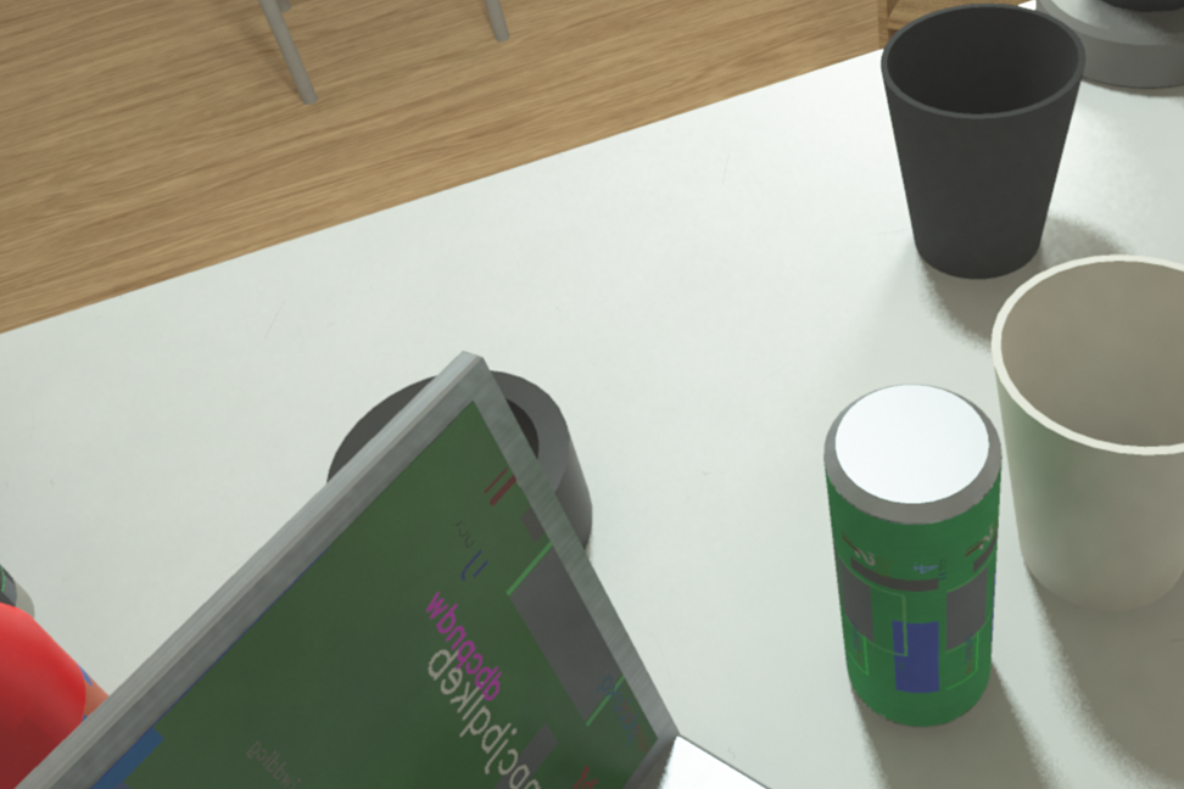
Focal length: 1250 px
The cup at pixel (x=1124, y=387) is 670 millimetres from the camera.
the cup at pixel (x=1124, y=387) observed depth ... 670 millimetres
